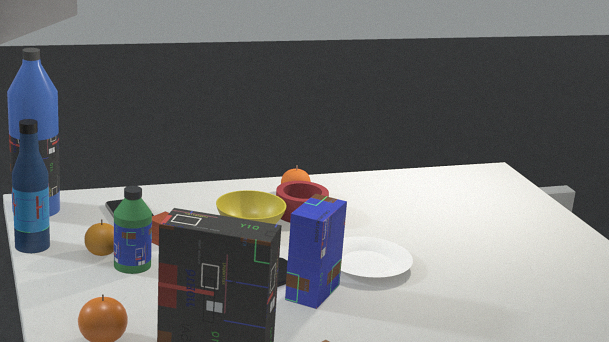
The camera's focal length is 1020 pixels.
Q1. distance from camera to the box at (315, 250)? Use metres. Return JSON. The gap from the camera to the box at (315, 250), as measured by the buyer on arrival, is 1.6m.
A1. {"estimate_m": 1.6}

